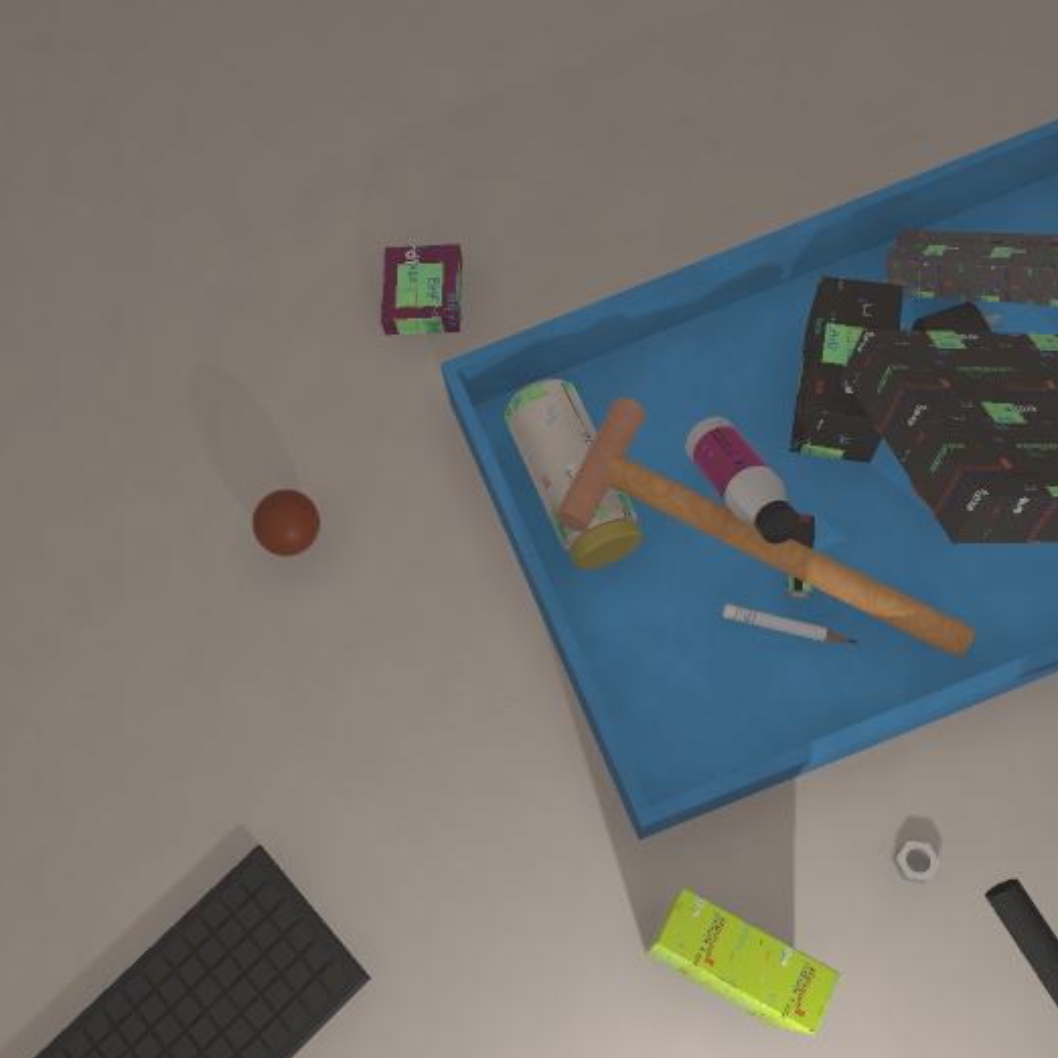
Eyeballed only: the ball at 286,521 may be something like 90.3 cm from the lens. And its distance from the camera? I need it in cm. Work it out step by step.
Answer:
Real size ≈ 5.5 cm
Edges: (262, 546), (309, 498)
Size in the image = √((309 - 262)² + (546 - 498)²) = 67 px
Focal length ≈ 1180 px
Depth = focal length × real size / size in the image = 1180 × 5.5 / 67 = 96.9 cm
